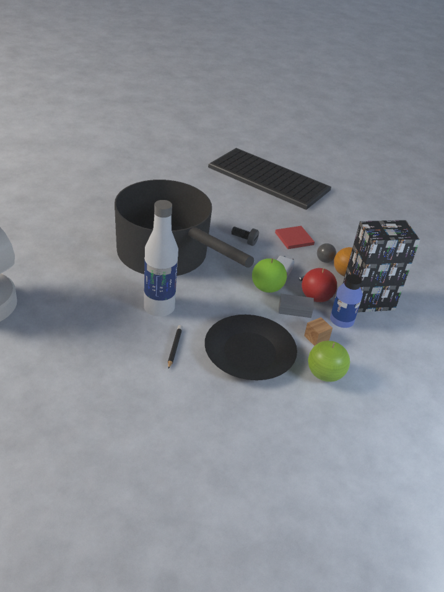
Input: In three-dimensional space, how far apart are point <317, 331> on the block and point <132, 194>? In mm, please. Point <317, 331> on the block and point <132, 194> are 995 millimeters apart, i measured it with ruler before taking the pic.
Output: 995
